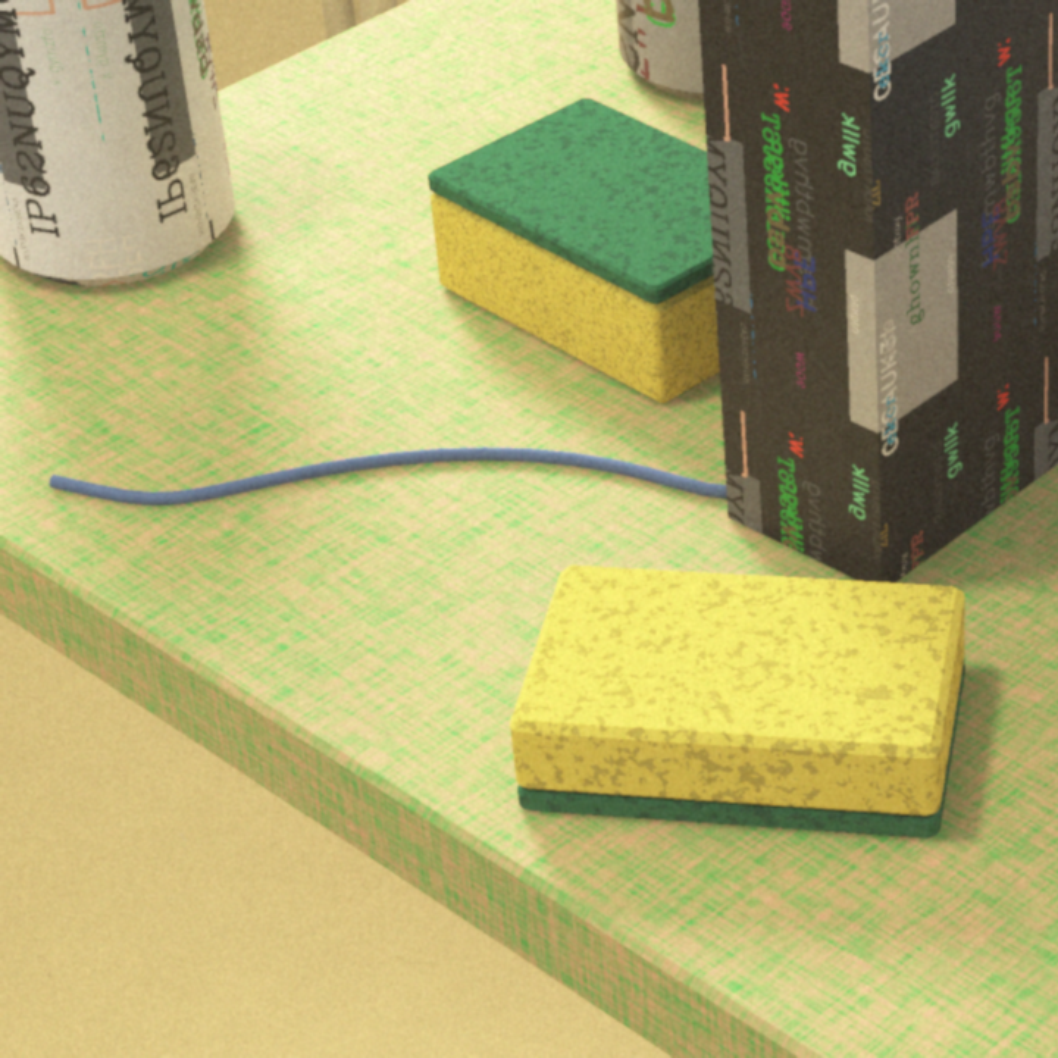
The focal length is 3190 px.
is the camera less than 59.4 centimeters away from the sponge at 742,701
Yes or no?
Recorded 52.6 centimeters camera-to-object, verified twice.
yes

